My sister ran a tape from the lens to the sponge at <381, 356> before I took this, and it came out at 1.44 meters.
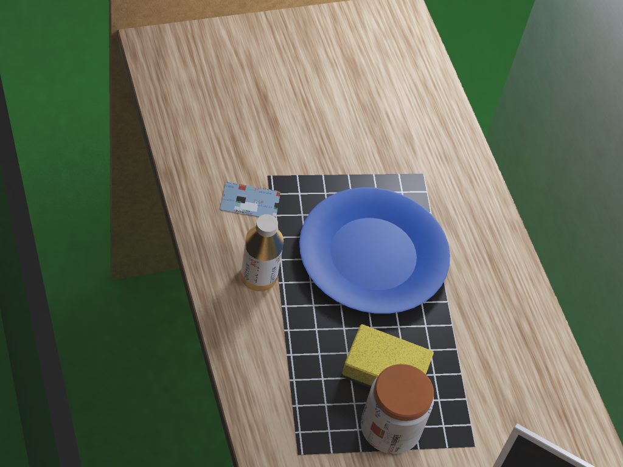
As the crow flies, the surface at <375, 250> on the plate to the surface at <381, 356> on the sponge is 0.16 meters.
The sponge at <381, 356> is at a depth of 1.44 meters.
